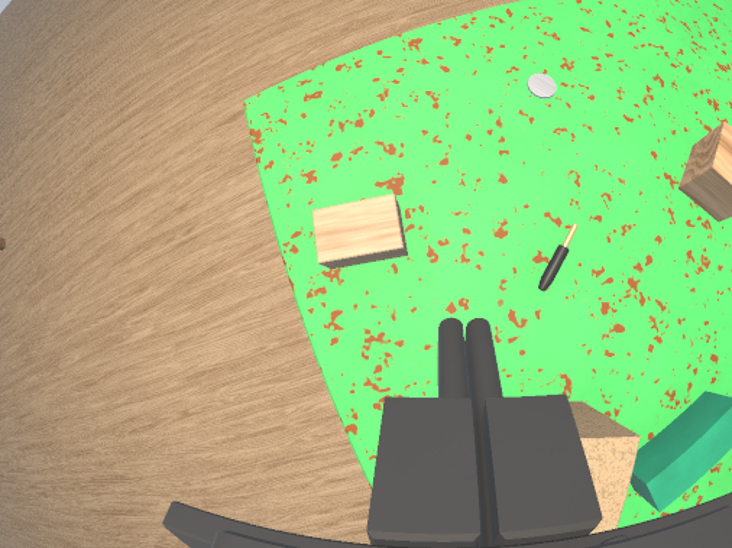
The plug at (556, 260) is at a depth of 21 centimeters.
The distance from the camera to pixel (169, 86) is 110.9 centimeters.
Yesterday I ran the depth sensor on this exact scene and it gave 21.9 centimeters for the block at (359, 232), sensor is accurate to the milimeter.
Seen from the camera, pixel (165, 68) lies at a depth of 115.4 centimeters.
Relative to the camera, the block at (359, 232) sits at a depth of 21.9 centimeters.
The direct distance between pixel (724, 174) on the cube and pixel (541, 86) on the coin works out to 14.9 centimeters.
